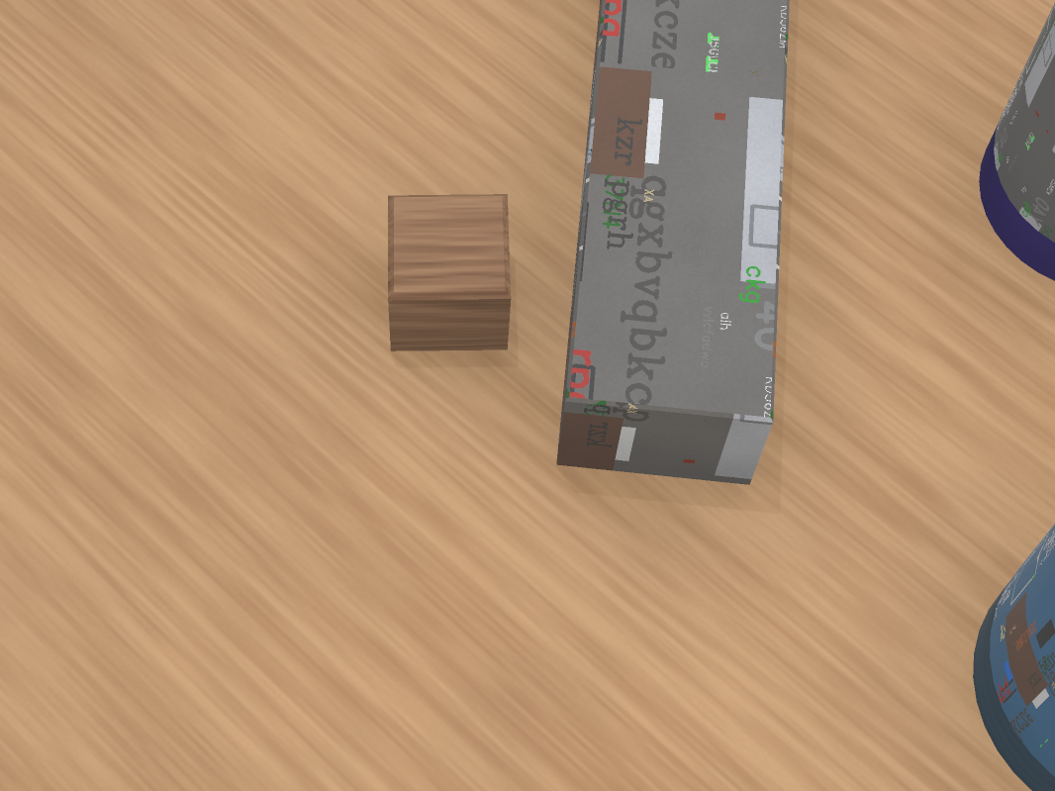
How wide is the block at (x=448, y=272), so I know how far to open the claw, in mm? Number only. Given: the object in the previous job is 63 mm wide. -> 29
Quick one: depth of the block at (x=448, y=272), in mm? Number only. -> 447
